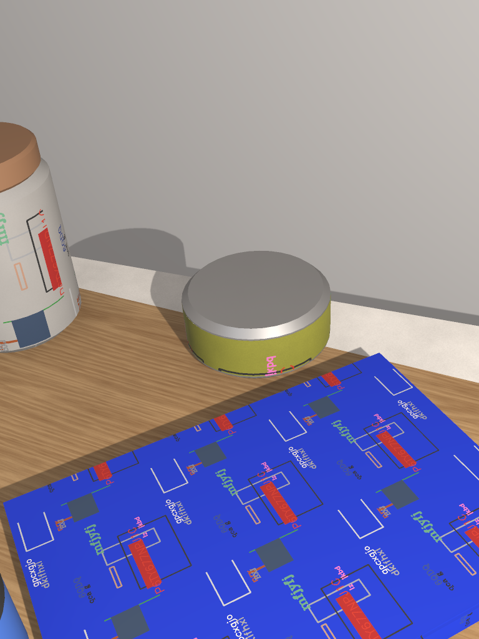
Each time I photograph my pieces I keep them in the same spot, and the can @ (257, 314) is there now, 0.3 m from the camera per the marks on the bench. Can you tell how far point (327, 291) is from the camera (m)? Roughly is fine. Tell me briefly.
The depth is 0.31 m.
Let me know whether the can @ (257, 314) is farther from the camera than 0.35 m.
No.
